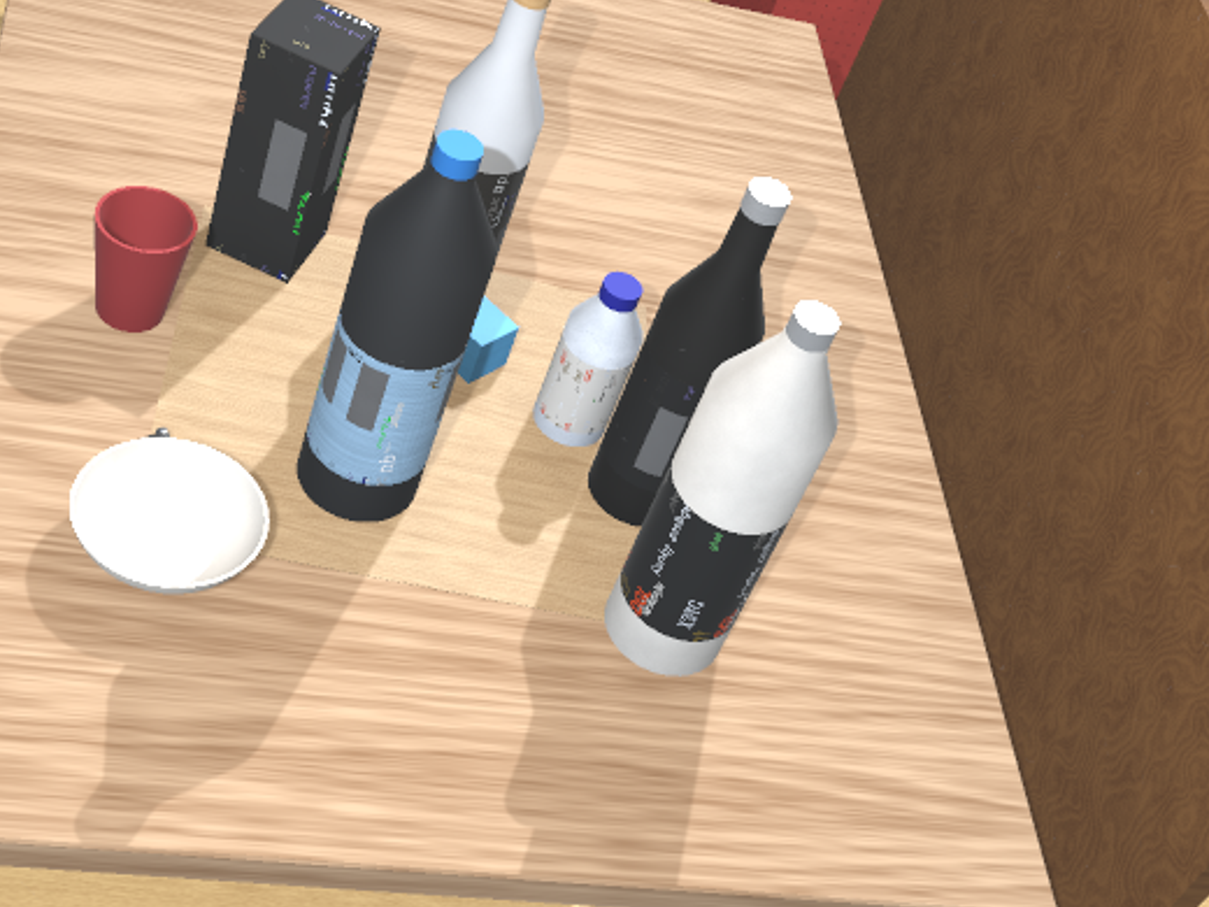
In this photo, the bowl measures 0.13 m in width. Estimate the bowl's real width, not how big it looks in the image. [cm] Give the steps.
Real size ≈ 13.0 cm (given)
There's nothing to calculate: the width is 13.0 cm.
